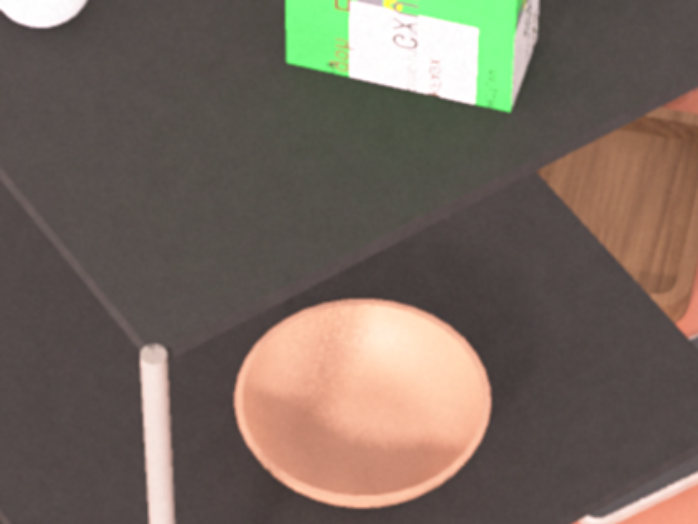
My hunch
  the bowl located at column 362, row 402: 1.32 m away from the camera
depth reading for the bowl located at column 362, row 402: 1.83 m
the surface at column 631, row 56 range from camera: 1.63 m
